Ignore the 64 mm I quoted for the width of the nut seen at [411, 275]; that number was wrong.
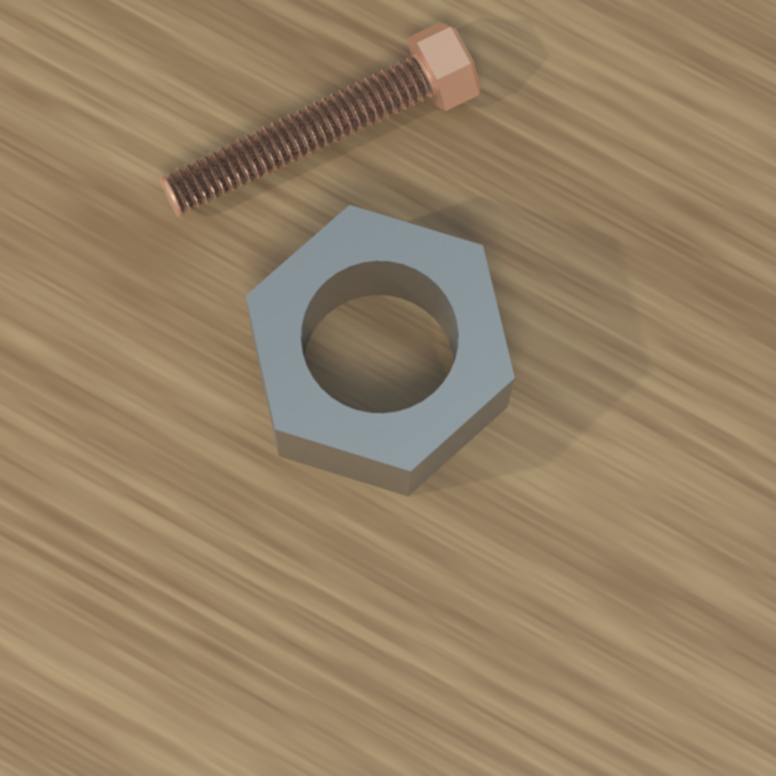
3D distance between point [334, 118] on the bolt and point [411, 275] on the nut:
32 mm
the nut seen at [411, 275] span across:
39 mm
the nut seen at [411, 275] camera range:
433 mm
